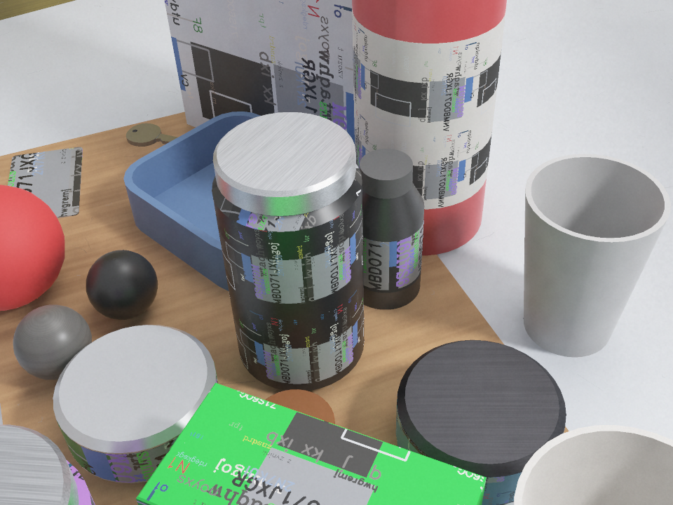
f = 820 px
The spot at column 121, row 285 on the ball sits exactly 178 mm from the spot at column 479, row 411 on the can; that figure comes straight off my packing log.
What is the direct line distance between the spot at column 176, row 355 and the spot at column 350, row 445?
108 mm.
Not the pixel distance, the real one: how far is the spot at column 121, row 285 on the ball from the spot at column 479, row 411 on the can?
178 mm.
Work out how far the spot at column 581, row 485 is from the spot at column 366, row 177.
159 mm.
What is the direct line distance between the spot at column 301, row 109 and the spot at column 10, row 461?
291 mm.
